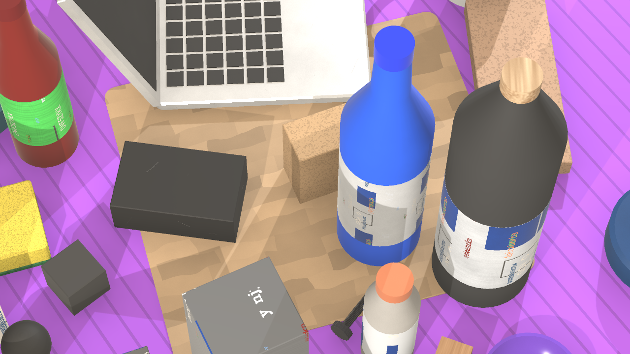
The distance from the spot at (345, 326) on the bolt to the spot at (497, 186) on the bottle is 9 in.
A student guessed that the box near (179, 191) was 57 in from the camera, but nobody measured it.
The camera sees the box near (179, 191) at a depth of 54 in.
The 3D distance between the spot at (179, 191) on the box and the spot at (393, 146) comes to 10 in.
